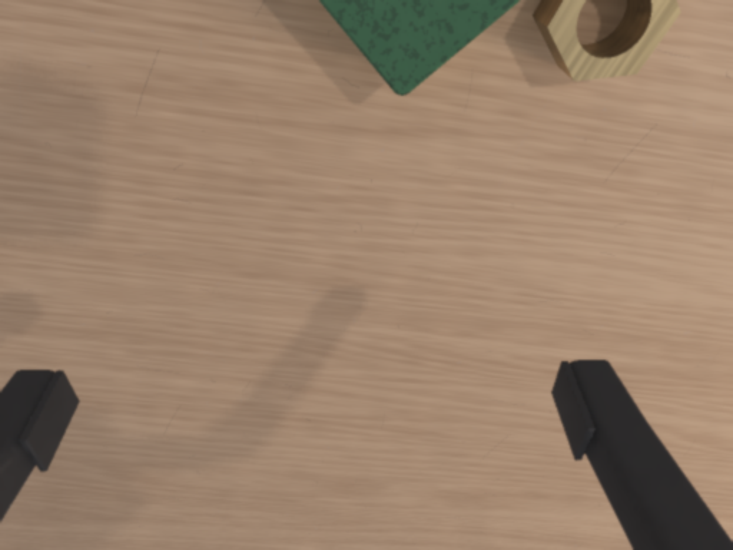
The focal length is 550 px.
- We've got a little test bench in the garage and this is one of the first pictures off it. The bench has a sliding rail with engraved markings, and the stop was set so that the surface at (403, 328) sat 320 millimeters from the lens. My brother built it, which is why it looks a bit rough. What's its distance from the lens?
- You said it's 320 millimeters.
